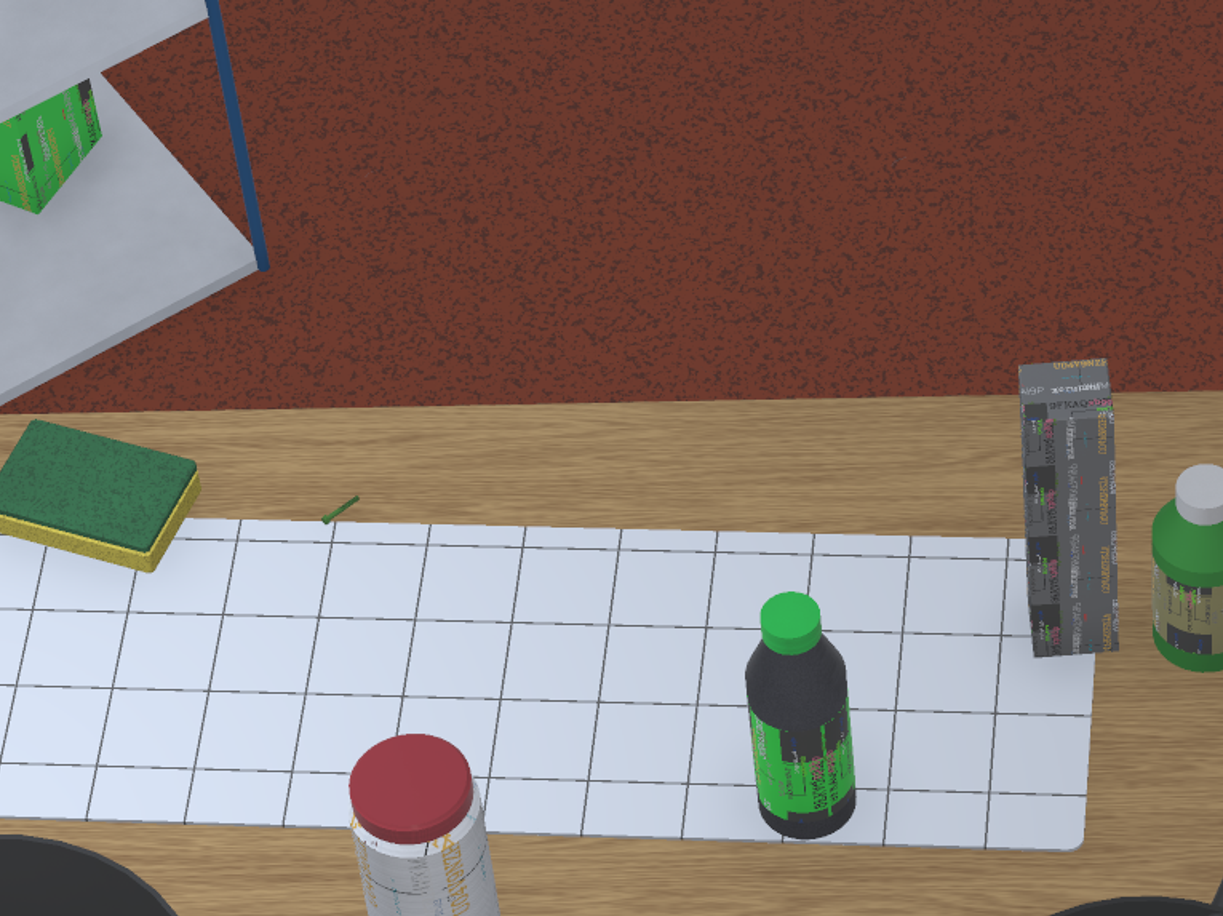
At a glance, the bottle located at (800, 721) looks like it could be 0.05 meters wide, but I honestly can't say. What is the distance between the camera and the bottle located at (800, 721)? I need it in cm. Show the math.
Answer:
Actual size ≈ 4.9 cm
Edges: (750, 720), (847, 711)
Size in pixels = √((847 - 750)² + (720 - 711)²) = 97 px
Focal length ≈ 5540 px
Distance from the camera = focal length × actual size / size in pixels = 5540 × 4.9 / 97 = 279.9 cm
